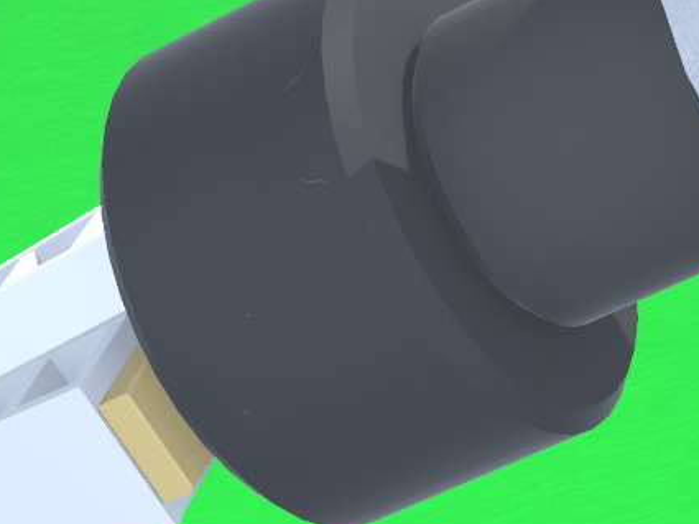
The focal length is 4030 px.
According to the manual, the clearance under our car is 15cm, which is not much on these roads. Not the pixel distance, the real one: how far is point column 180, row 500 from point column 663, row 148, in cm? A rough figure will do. 9cm.
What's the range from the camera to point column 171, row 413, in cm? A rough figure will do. 61cm.
